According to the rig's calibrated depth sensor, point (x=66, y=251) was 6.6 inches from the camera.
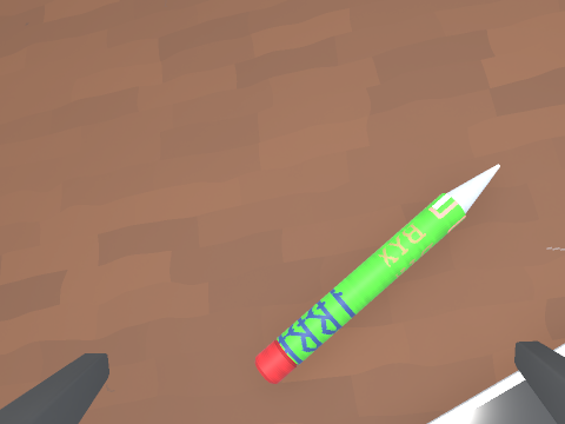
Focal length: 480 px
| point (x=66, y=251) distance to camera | 6.6 inches |
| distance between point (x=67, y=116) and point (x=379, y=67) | 4.7 inches |
